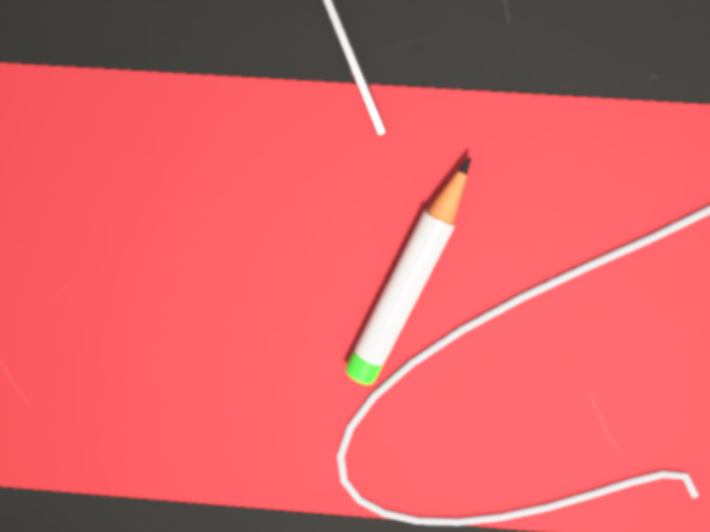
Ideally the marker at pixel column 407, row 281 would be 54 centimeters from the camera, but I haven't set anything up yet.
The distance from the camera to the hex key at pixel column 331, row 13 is 40 centimeters.
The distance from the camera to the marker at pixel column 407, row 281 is 42 centimeters.
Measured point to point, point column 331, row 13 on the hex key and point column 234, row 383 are 18 centimeters apart.
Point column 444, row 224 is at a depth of 41 centimeters.
